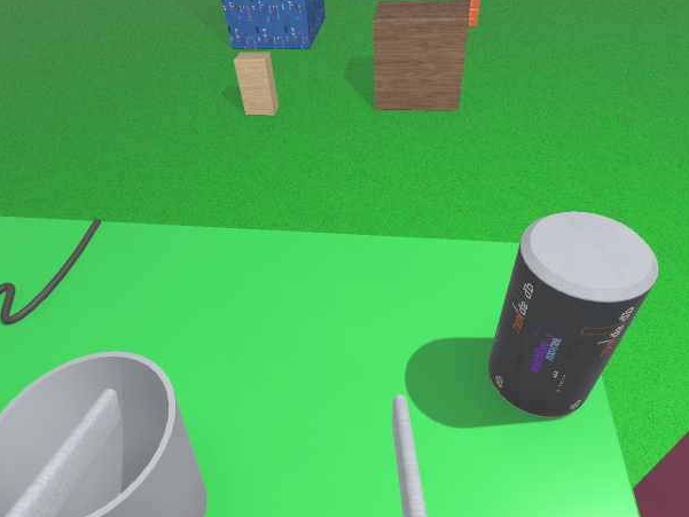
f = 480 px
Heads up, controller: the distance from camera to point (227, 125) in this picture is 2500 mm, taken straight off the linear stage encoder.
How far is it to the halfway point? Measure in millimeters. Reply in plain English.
That would be 1250 mm.
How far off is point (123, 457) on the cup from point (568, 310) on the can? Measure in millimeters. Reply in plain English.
The vector from point (568, 310) on the can to point (123, 457) on the cup has a length of 300 mm.
